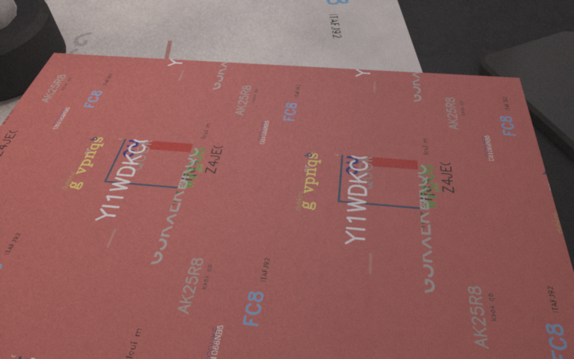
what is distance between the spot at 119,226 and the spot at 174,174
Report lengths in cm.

3.2 centimetres

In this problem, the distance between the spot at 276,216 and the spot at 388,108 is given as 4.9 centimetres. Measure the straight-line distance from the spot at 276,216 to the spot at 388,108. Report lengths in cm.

4.9 centimetres

